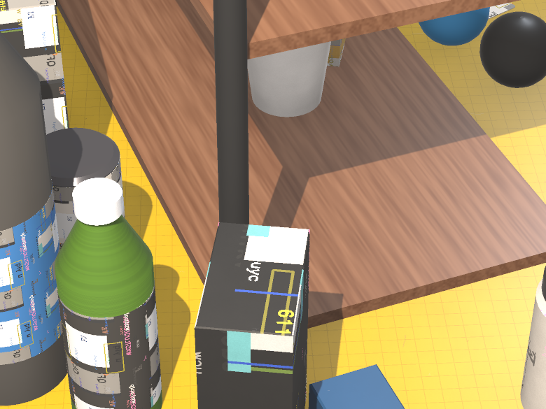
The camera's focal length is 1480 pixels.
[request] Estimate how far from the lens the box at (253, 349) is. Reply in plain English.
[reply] The distance between the lens and the box at (253, 349) is 86 centimetres.
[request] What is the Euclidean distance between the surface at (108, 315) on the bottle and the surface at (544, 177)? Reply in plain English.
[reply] The 3D distance between the surface at (108, 315) on the bottle and the surface at (544, 177) comes to 44.4 centimetres.
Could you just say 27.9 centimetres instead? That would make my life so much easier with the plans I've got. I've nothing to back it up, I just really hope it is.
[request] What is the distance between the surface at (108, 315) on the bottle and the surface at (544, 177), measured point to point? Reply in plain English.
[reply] The direct distance between the surface at (108, 315) on the bottle and the surface at (544, 177) works out to 44.4 centimetres.
